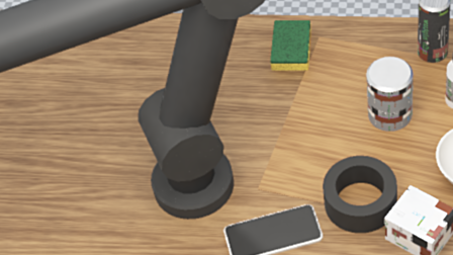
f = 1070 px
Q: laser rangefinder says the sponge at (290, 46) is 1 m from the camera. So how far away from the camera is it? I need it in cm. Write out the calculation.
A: Depth = 100.0 cm (your figure)
No estimate is needed, so the answer is 100.0 cm.
